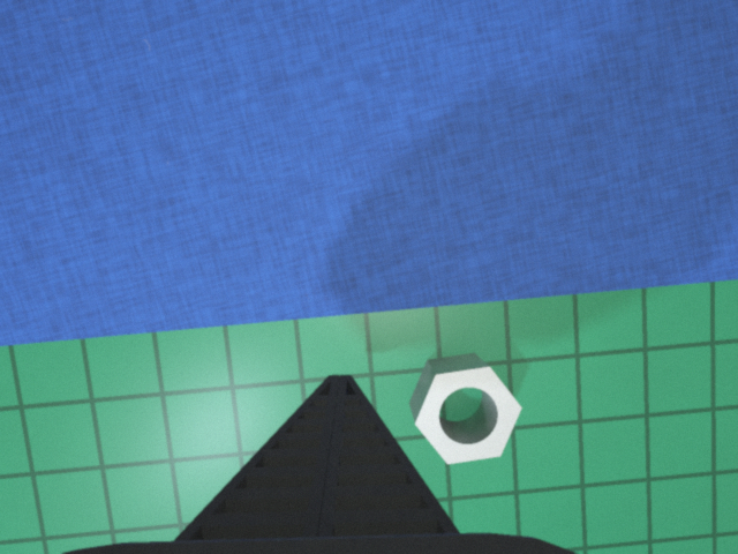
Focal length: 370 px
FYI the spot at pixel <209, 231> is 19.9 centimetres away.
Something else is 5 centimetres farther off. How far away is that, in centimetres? 24.9 centimetres
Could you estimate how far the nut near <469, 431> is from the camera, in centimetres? 19.8 centimetres
